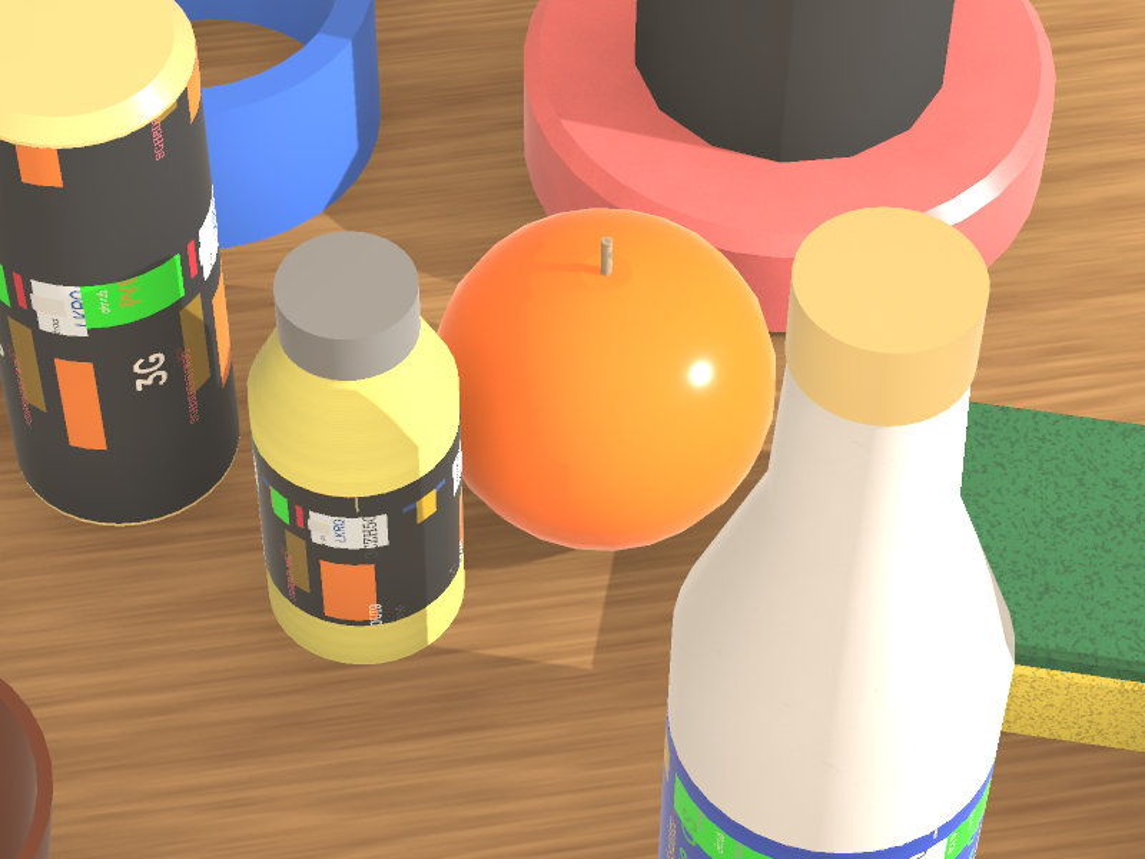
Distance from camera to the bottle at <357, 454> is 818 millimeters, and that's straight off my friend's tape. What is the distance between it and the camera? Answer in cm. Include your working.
Distance ≈ 81.8 cm (given)
There's nothing to calculate: the depth is 81.8 cm.
